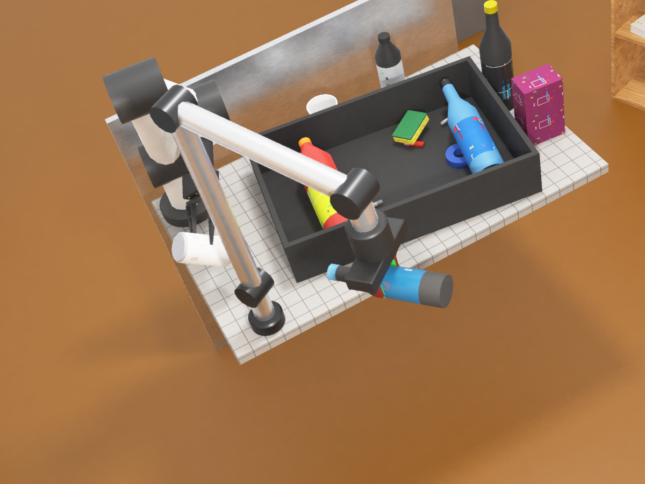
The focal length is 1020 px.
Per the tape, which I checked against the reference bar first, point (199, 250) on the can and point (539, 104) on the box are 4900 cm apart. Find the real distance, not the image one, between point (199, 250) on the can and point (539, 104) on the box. About 85 cm, going by the photo. Is 4900 cm a typo?
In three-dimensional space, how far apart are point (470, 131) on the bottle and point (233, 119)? Approximately 67 cm.
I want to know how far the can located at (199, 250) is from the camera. Approximately 217 cm.
